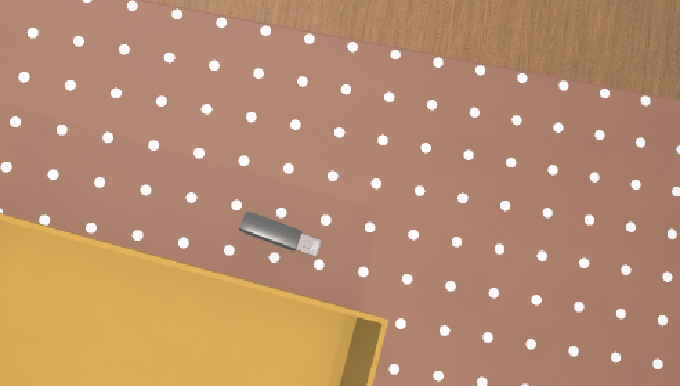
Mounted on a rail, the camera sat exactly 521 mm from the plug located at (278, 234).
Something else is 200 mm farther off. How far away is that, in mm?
721 mm
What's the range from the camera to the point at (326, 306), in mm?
437 mm
